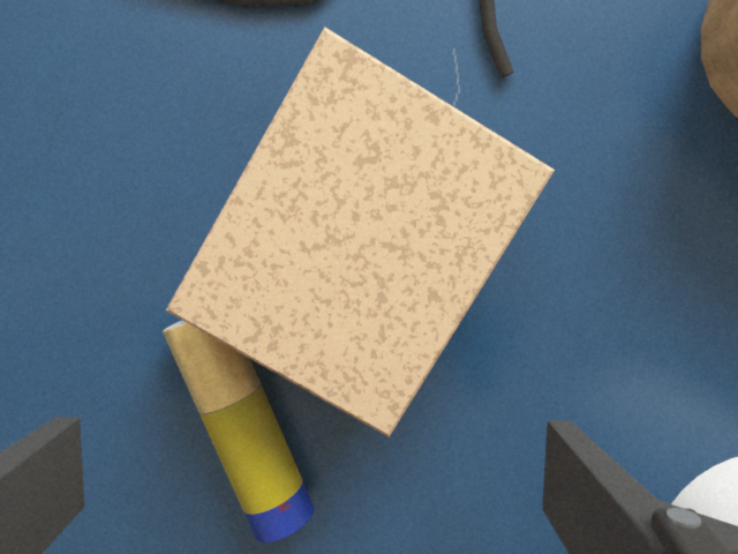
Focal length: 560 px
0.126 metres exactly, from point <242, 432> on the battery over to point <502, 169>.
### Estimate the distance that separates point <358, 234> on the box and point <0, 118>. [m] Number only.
0.15

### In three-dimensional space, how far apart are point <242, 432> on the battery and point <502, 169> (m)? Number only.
0.126

